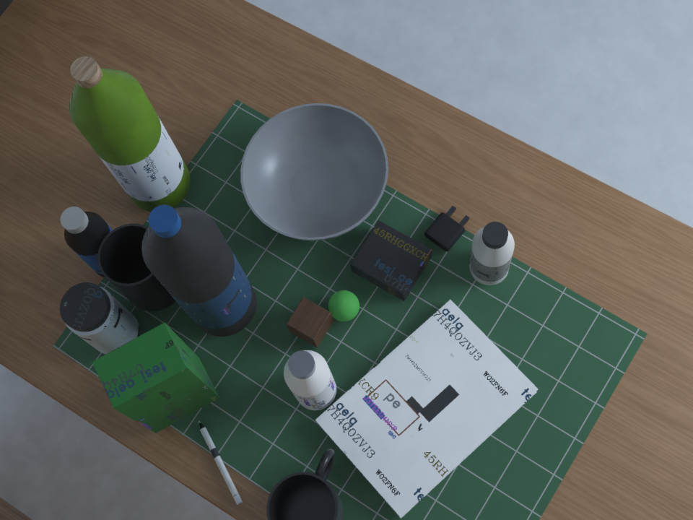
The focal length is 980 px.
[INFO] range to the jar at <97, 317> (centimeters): 115.1
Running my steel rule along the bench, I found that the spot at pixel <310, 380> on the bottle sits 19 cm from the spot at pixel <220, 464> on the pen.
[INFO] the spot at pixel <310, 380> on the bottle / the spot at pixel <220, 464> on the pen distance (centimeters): 19
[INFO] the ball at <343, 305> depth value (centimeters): 124
